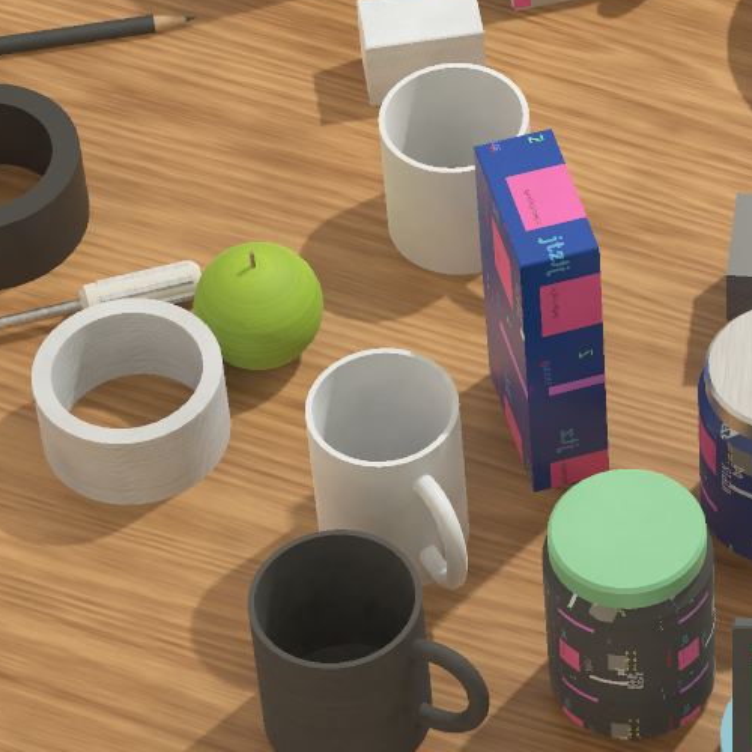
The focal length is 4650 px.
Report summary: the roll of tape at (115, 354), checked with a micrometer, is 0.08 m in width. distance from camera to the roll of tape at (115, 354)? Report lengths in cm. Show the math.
Actual span ≈ 8.0 cm (from the question)
Endpoints: (38, 417), (224, 386)
Span in the image = √((224 − 38)² + (417 − 386)²) = 189 px
Distance from the camera = focal length × actual span / span in the image = 4650 × 8.0 / 189 = 196.8 cm
